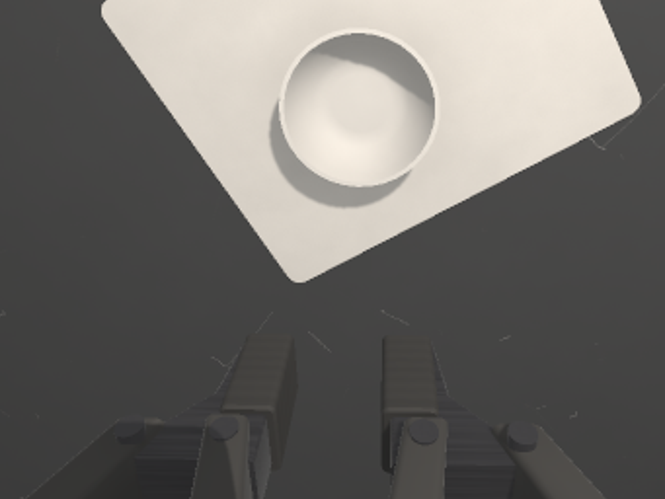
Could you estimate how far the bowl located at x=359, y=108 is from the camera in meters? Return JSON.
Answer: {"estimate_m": 0.349}
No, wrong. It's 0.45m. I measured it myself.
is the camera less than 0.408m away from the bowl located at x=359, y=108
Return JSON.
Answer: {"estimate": false}
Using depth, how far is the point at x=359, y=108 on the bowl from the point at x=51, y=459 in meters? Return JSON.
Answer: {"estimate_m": 0.553}
